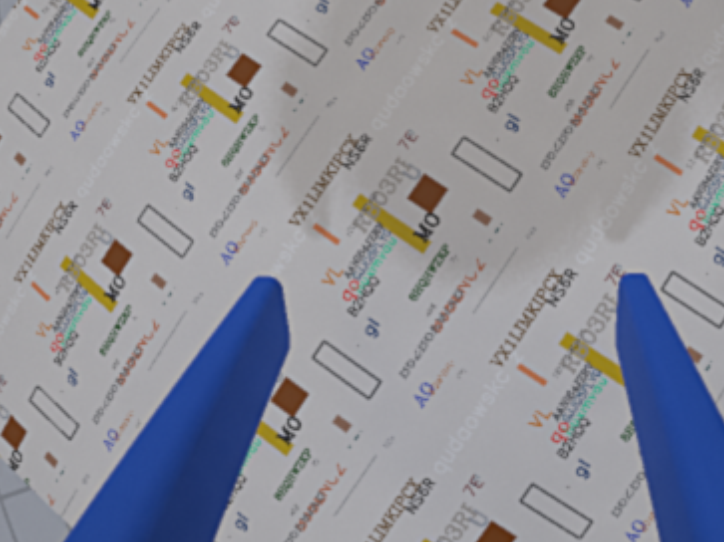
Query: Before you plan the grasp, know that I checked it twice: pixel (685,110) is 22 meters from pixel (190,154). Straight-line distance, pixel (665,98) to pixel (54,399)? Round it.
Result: 0.17 meters
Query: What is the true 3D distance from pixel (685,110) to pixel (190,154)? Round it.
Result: I think there's been a mix-up: it looks like 0.12 meters, not 22 meters.
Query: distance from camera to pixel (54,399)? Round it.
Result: 0.19 meters
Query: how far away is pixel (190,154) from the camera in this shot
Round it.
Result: 0.19 meters
